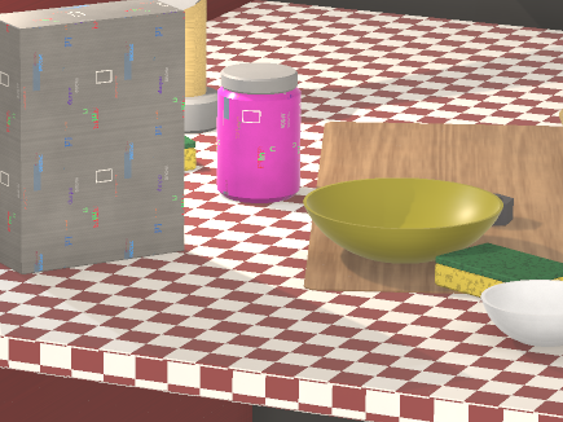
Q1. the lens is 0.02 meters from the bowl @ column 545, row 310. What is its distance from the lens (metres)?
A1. About 3.14 meters, going by the photo. Is 0.02 meters a typo?

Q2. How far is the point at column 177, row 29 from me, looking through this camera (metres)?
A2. It's 3.29 meters away.

